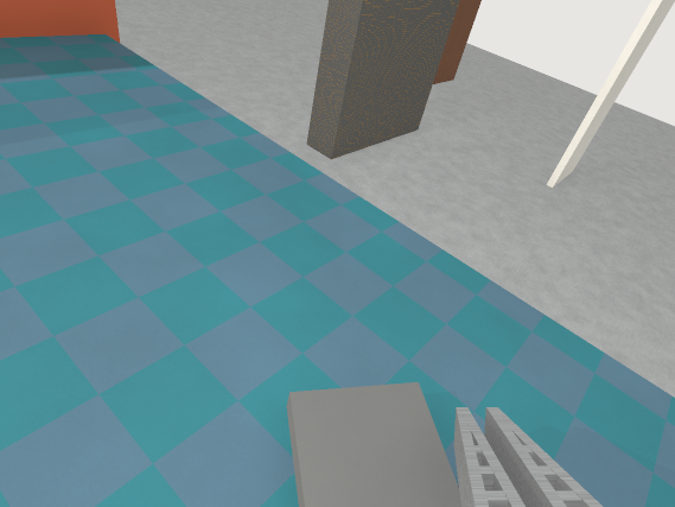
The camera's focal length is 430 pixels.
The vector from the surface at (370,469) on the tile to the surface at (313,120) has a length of 1727 millimetres.
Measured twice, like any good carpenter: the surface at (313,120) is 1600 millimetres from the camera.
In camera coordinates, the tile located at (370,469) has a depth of 118 millimetres.
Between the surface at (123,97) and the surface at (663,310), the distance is 1535 millimetres.
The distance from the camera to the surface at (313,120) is 1600 millimetres.
